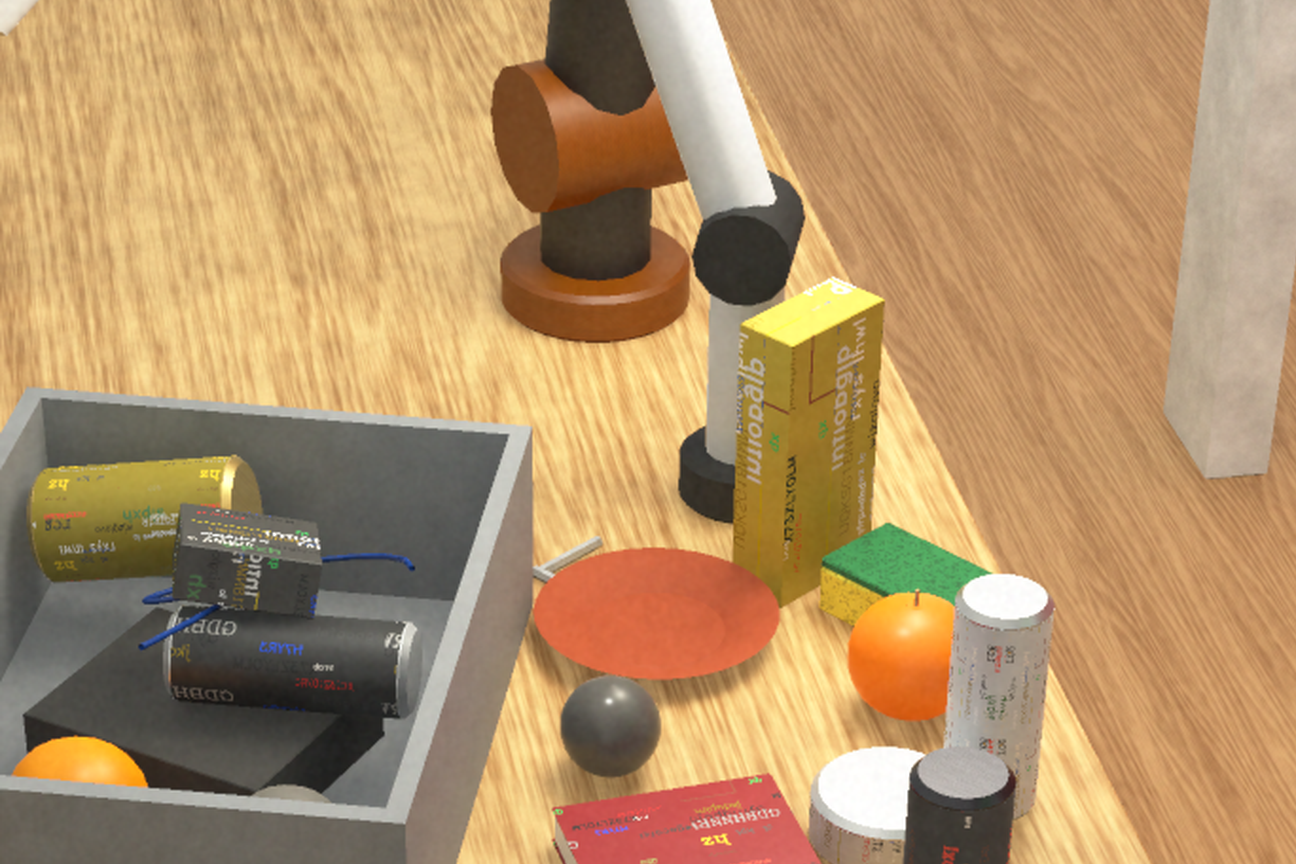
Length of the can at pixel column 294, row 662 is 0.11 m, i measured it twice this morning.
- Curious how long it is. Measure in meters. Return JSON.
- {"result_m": 0.11}
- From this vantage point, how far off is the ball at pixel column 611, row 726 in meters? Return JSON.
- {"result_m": 1.5}
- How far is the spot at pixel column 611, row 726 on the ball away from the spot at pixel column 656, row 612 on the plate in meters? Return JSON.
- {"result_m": 0.15}
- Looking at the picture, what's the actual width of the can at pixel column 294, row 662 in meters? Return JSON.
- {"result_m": 0.04}
